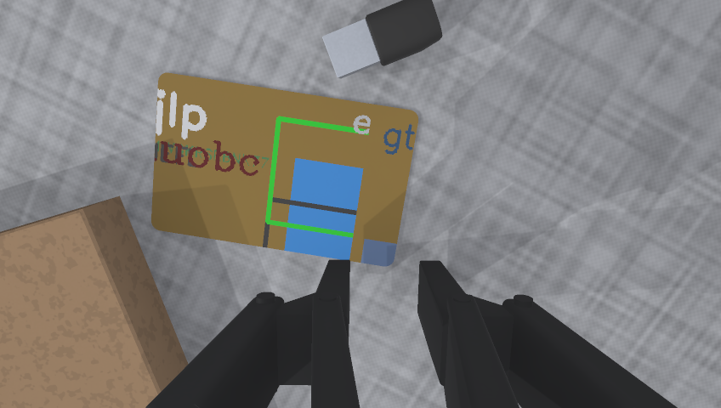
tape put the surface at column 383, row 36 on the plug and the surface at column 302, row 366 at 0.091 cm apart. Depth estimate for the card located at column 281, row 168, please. 0.153 m
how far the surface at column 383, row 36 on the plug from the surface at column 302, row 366 Roughly 0.091 m. The 0.091 cm figure must have the wrong number or unit.
